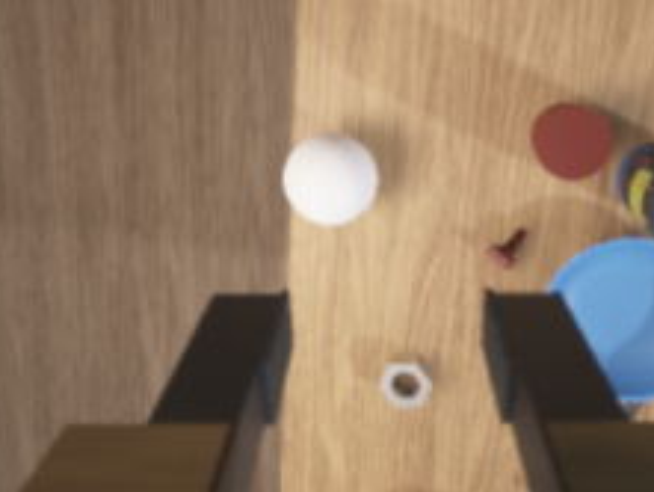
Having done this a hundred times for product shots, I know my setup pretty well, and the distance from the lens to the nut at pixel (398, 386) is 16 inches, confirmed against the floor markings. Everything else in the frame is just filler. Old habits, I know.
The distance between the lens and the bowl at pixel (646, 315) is 13.4 inches.
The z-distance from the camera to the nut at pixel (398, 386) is 16 inches.
